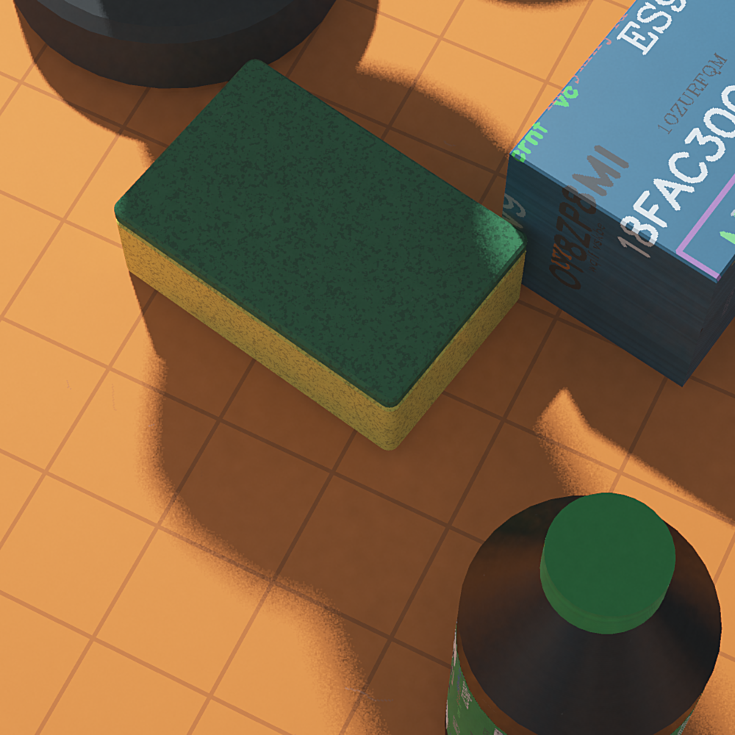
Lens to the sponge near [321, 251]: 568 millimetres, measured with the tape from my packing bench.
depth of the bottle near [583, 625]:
425 millimetres
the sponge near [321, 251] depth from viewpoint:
568 millimetres
